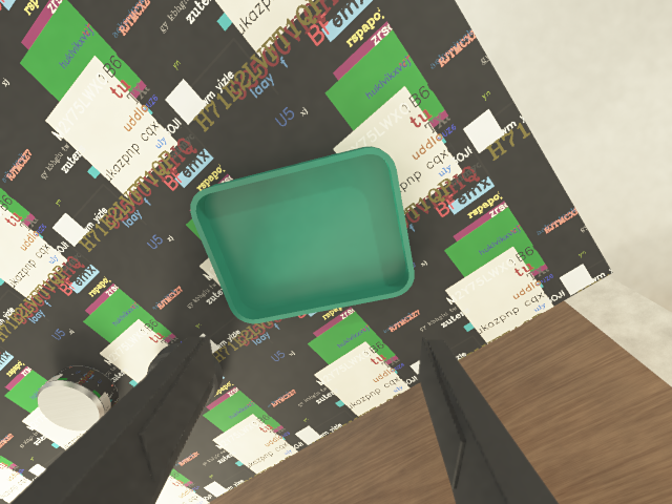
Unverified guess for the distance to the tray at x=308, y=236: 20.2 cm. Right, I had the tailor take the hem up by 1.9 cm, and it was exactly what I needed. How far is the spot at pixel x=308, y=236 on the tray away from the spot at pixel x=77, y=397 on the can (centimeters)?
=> 35.7 centimetres
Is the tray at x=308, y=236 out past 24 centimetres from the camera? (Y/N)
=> Y
